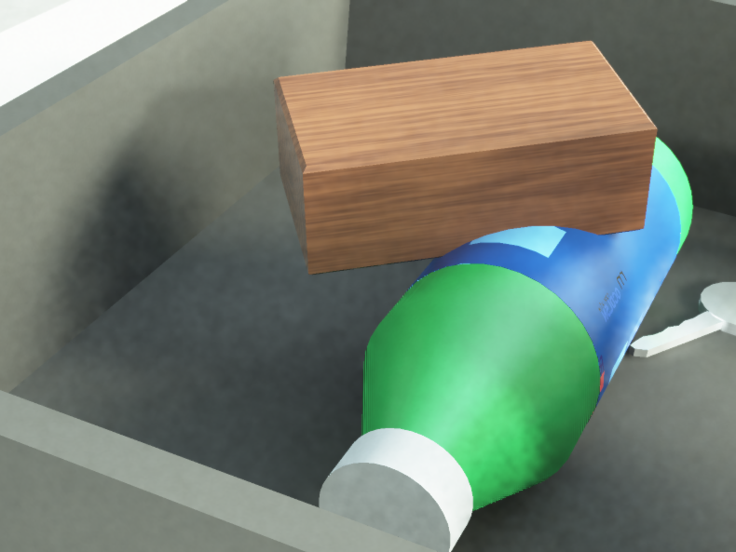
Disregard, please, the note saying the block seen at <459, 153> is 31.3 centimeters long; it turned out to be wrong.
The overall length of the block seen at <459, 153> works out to 9.5 centimeters.
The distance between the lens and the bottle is 29.1 centimeters.
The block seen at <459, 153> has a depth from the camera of 31.2 centimeters.
